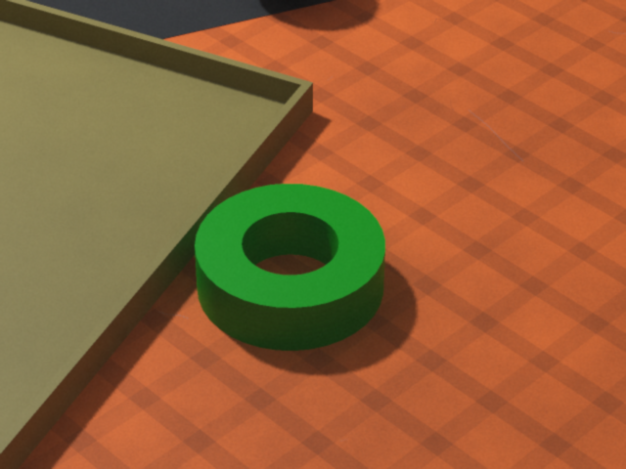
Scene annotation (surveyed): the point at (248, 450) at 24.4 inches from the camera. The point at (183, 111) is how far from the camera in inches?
30.3
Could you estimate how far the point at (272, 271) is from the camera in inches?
27.3
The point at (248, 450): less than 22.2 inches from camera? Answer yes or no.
no
